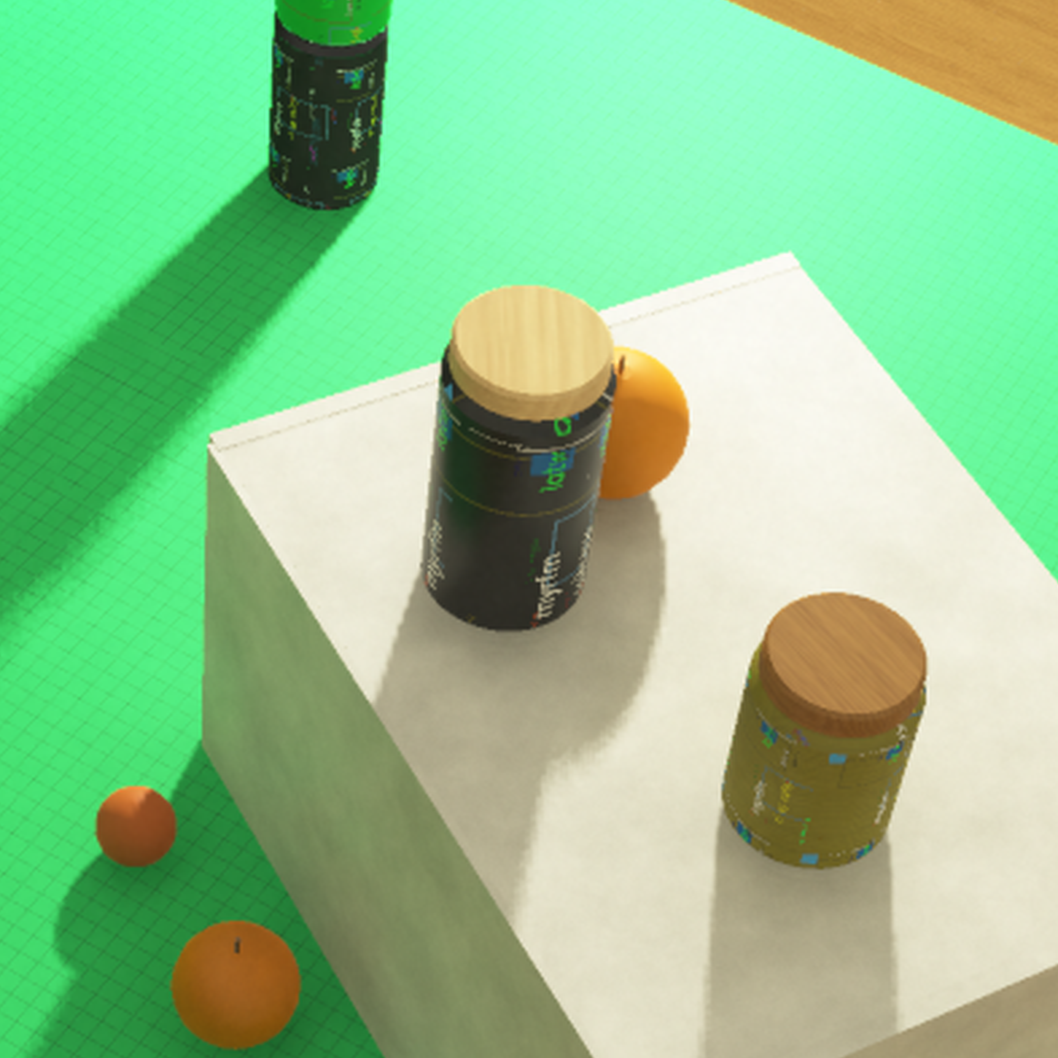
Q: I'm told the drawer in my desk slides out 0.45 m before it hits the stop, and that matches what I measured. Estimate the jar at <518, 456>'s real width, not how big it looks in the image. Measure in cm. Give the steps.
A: Distance ≈ 127.8 cm
Endpoints: (433, 444), (601, 471)
Apparent span = √((601 - 433)² + (471 - 444)²) = 170 px
Focal length ≈ 3090 px
Real span = distance · apparent span / focal length = 127.8 · 170 / 3090 = 7.0 cm
